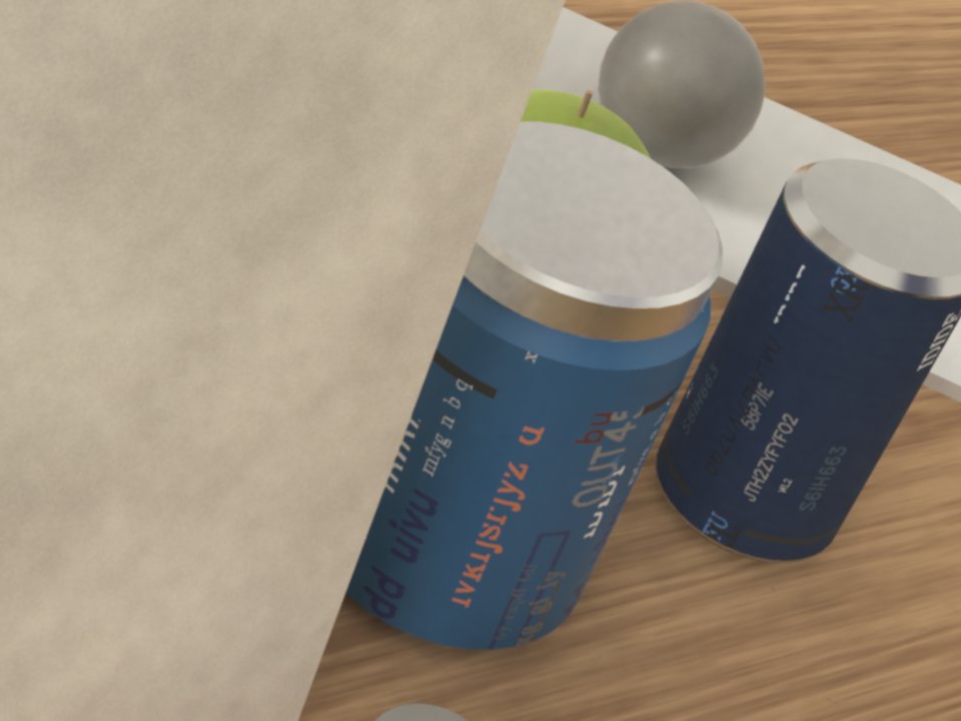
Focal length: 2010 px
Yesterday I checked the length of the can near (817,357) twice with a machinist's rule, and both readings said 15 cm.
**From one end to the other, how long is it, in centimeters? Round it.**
15

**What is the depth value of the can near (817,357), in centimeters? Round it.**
68

